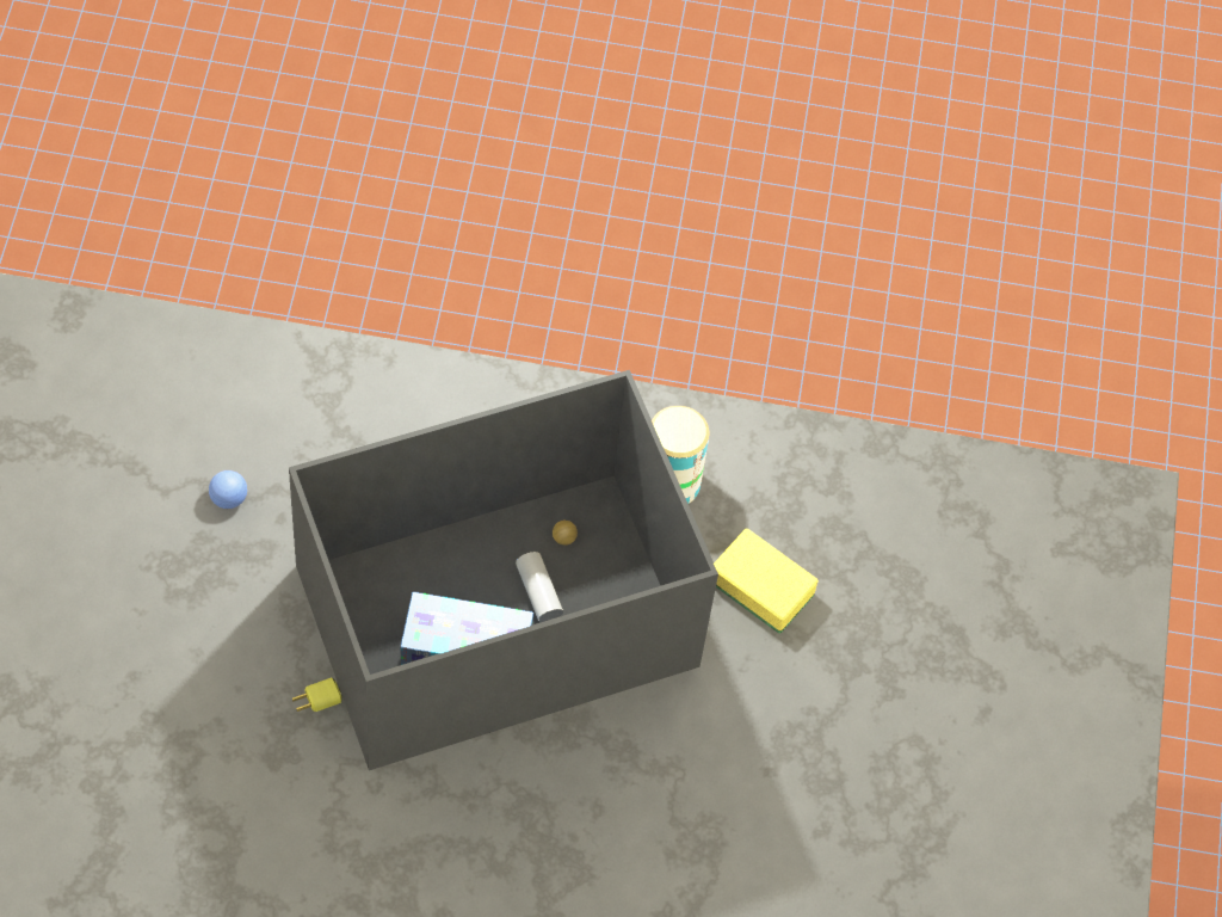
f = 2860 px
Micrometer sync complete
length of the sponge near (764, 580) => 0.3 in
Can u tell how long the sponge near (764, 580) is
About 0.3 feet, going by the photo. Is 0.3 in a typo?
